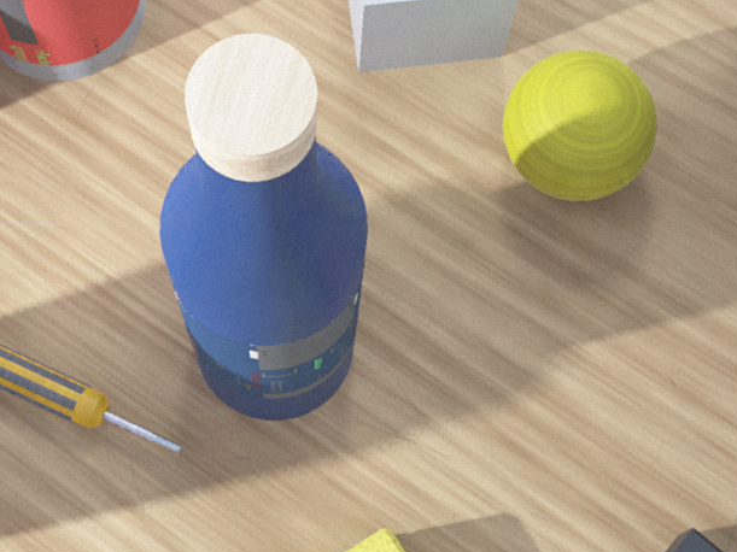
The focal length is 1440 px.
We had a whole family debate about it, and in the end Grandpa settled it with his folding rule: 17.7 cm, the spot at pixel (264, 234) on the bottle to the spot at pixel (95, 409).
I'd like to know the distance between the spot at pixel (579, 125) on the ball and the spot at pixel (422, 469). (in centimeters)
13.7 cm
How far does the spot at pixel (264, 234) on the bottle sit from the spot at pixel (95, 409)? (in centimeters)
17.7 cm
